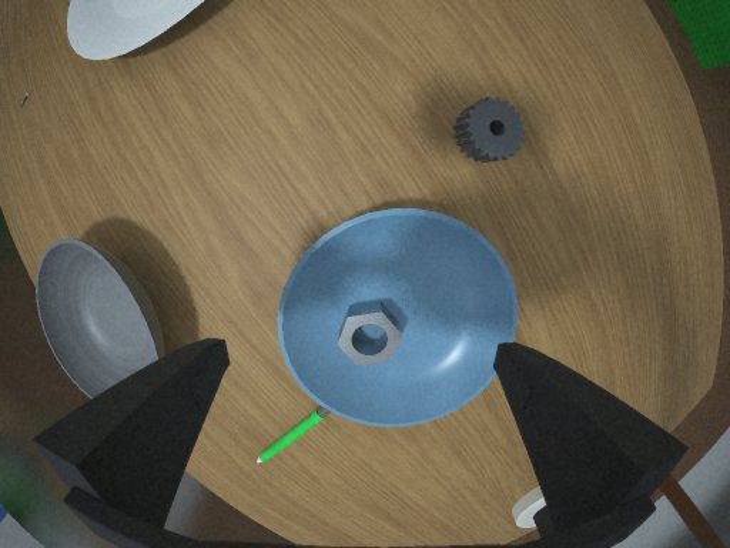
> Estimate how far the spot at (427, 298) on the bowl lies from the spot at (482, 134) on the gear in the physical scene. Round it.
10 centimeters.
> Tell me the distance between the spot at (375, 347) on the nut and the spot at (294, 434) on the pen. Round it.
10 centimeters.
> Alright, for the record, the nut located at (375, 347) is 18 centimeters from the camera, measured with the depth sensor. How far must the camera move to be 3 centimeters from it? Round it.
15 centimeters.
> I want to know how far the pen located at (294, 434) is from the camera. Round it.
21 centimeters.
